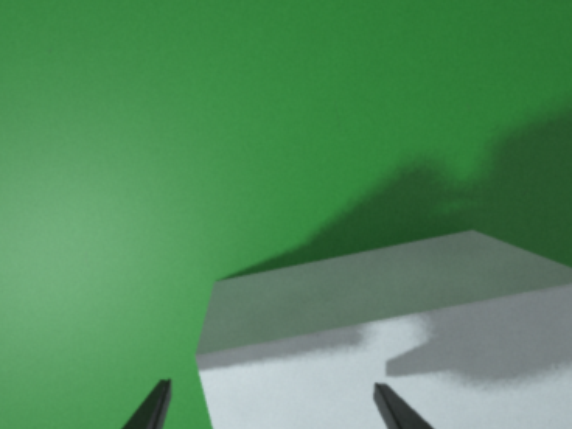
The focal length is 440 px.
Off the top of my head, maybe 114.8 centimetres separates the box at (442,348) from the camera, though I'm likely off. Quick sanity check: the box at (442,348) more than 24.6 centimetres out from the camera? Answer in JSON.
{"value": false}
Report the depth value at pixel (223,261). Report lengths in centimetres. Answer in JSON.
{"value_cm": 23}
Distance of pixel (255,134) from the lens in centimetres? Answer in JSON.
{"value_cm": 22.2}
